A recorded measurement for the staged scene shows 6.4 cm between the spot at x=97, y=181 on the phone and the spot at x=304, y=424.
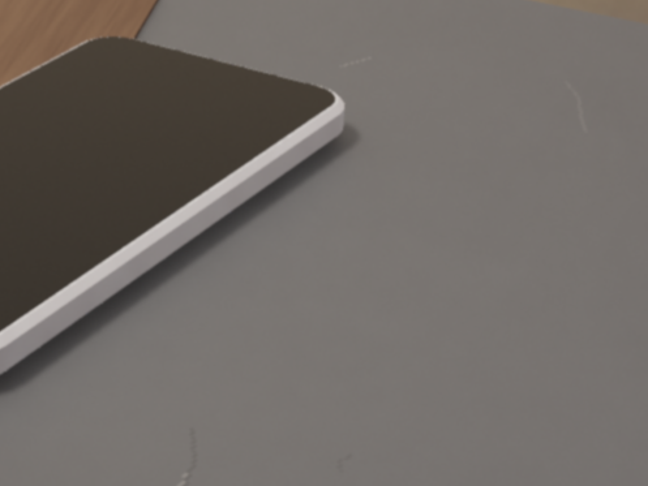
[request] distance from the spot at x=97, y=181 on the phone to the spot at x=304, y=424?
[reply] It comes to 6.4 cm.
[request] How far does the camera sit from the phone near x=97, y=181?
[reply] The depth is 32.2 cm.
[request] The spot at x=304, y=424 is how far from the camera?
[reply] That's 27.7 cm.
